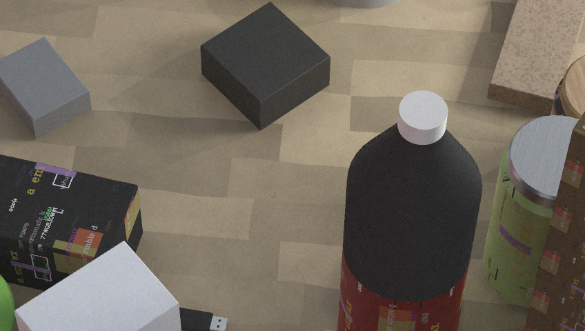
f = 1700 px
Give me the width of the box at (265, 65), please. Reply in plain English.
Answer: The box at (265, 65) has a width of 8.6 centimeters.
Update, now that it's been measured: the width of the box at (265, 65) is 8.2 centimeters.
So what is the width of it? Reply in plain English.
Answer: For the box at (265, 65), the width is 8.2 centimeters.
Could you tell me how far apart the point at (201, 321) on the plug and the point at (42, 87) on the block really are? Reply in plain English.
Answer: Between the point at (201, 321) on the plug and the point at (42, 87) on the block, the distance is 23.9 centimeters.
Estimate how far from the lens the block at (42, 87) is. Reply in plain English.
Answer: The depth of the block at (42, 87) is 133.7 centimeters.
